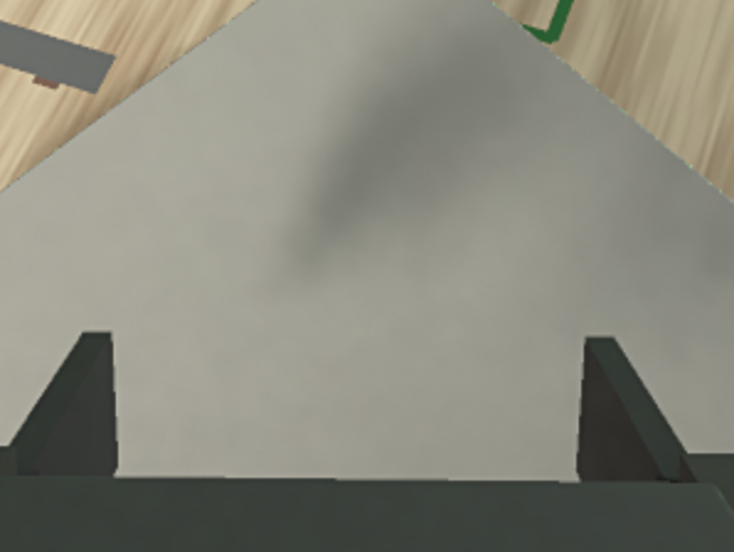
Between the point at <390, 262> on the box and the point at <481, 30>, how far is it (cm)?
5.4 cm

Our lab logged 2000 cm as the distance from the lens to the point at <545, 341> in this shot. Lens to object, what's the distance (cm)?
2000 cm can't be right. It looks like about 20.4 cm.

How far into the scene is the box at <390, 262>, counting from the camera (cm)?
21.1 cm

